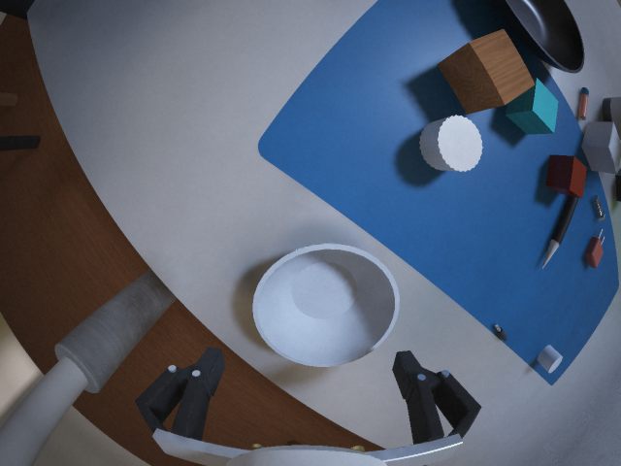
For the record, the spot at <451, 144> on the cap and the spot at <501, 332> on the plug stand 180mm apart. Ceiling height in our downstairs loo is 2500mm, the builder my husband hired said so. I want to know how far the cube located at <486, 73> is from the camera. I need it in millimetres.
87mm
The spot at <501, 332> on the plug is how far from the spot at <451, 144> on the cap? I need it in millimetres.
180mm
